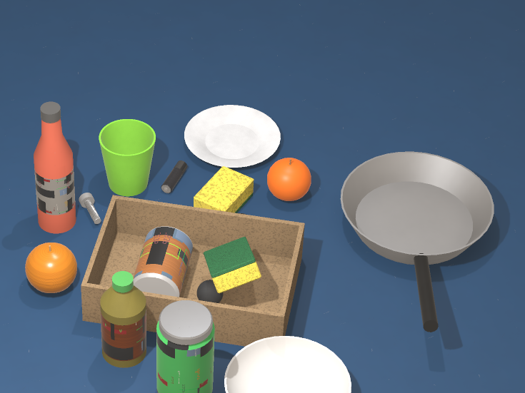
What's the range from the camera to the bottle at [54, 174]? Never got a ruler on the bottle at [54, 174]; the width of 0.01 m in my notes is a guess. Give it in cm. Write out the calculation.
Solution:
Physical size ~ 5.9 cm
Opposite edges: (34, 168), (72, 166)
Apparent size = sqrt((72 - 34)**2 + (168 - 166)**2) = 38 px
Focal length ~ 1630 px
Distance = focal length * physical size / apparent size = 1630 * 5.9 / 38 = 253.1 cm
